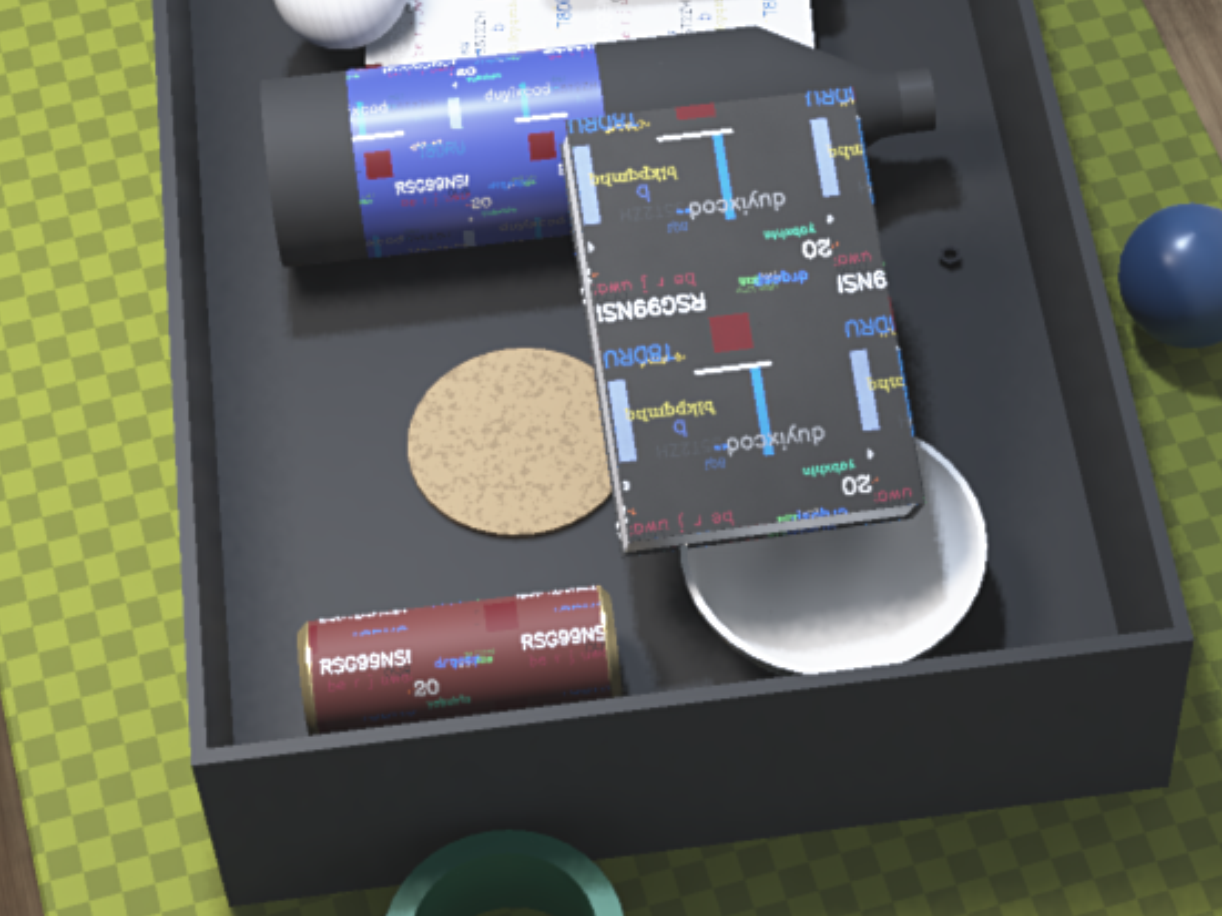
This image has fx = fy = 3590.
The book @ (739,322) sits 1.55 meters from the camera.
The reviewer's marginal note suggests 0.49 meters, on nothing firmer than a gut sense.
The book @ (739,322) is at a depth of 1.55 meters.
